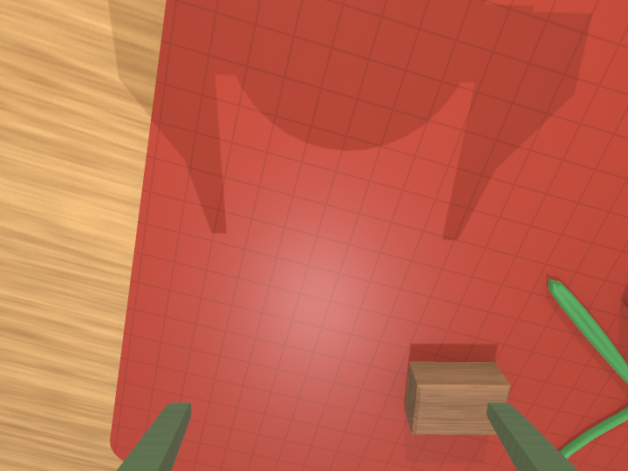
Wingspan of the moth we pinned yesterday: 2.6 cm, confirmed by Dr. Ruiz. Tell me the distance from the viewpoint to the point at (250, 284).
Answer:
16 cm.
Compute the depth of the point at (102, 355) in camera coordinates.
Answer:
17.3 cm.
